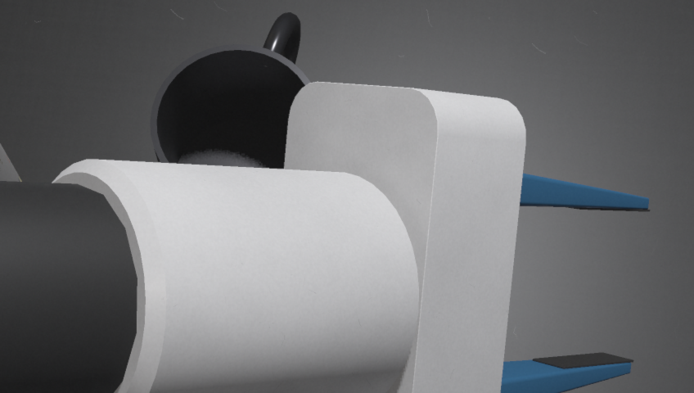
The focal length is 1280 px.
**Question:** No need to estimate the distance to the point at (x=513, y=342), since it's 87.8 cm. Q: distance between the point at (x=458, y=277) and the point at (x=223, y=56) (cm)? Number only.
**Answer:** 42.2

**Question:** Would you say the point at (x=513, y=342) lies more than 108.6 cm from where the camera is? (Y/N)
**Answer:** N

